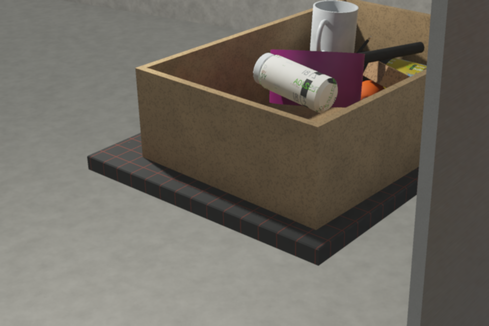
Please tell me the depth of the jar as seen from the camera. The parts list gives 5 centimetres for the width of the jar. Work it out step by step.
Physical size = 5.0 cm (given)
Edge pixels: (288, 98), (302, 65)
Apparent size = sqrt((302 - 288)^2 + (98 - 65)^2) = 36 px
Focal length: about 840 px
Distance from the camera = focal length * physical size / apparent size = 840 * 5.0 / 36 = 116.7 cm
